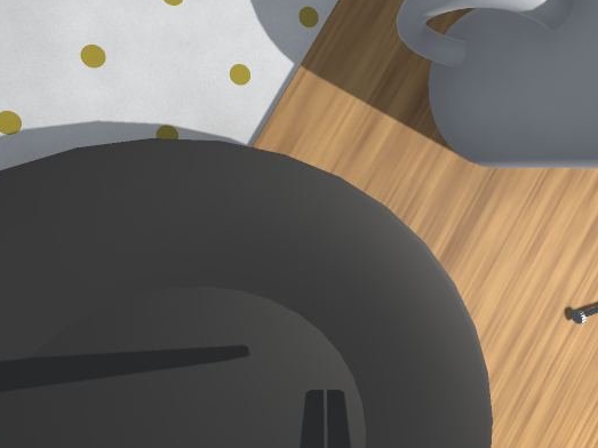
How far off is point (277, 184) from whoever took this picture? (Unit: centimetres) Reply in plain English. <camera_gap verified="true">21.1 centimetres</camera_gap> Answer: The distance between the lens and point (277, 184) is 21.1 centimetres.
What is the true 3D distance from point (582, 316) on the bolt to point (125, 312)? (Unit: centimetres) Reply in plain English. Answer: The distance from point (582, 316) on the bolt to point (125, 312) is 28.3 centimetres.
